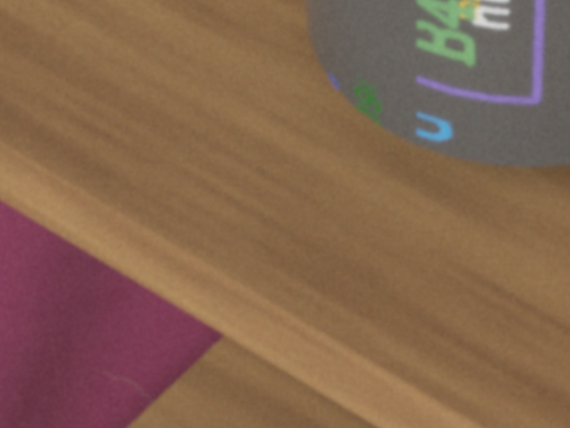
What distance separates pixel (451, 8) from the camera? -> 65.2 cm
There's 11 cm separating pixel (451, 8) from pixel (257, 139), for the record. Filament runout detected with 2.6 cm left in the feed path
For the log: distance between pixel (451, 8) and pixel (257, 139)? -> 11 cm
